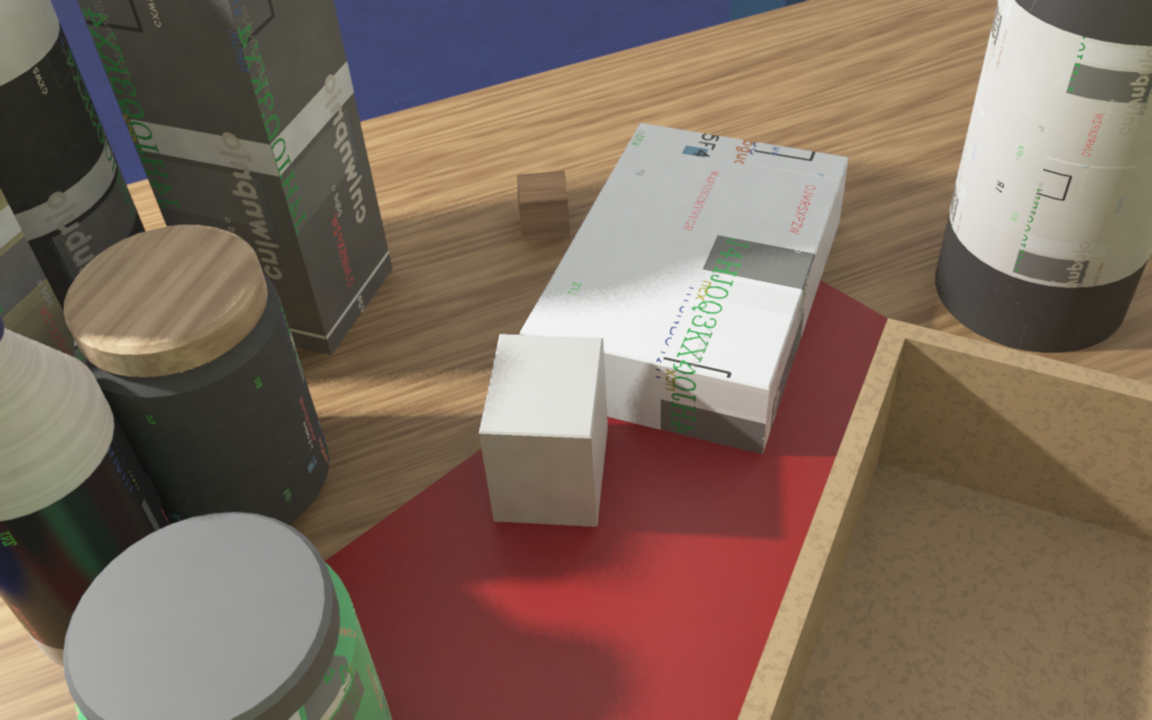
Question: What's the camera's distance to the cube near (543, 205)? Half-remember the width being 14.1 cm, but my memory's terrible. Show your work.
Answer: True size ~ 2.4 cm
Edges: (519, 207), (567, 203)
Size in pixels = sqrt((567 - 519)**2 + (207 - 203)**2) = 48 px
Focal length ~ 1130 px
Distance = focal length * true size / size in pixels = 1130 * 2.4 / 48 = 56.5 cm
